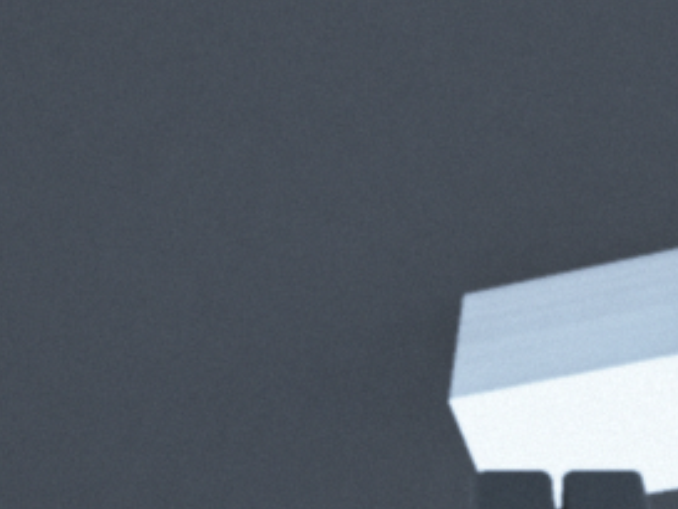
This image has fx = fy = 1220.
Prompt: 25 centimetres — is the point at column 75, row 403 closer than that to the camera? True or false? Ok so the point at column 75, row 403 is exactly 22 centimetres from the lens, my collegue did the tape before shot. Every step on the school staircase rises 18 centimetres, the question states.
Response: true

